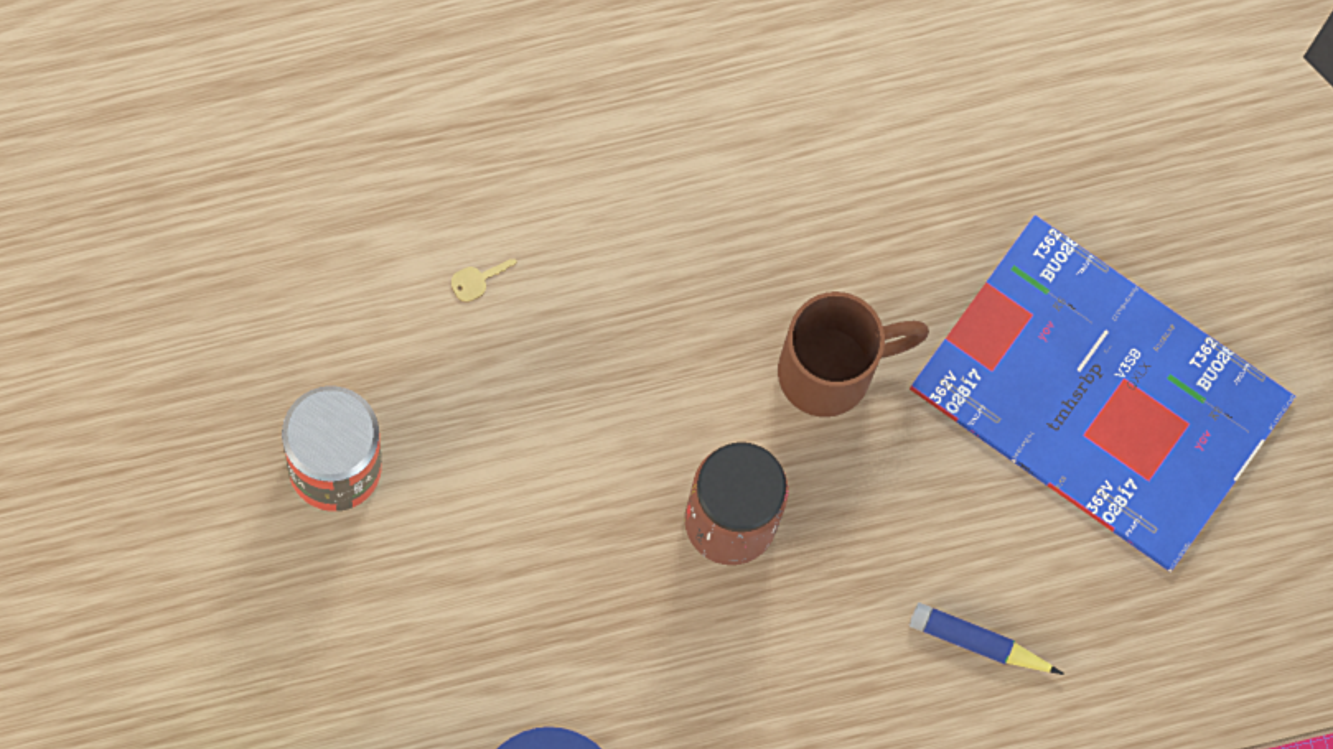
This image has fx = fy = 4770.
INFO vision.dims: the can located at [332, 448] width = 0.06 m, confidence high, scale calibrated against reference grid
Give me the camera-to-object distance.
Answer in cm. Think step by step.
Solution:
True size = 6.0 cm (your figure)
Endpoints: (286, 454), (379, 443)
Size in pixels = sqrt((379 - 286)^2 + (454 - 443)^2) = 94 px
Distance = focal length * true size / size in pixels = 4770 * 6.0 / 94 = 304.5 cm
